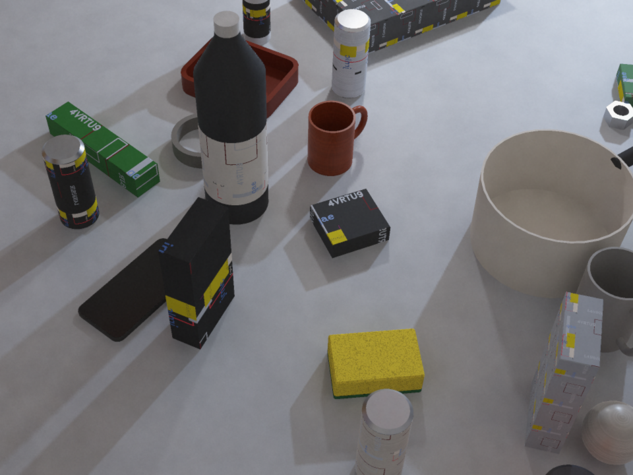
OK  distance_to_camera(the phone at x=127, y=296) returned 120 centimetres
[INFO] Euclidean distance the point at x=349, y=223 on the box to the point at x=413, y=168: 17 centimetres
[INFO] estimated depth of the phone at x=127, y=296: 120 centimetres
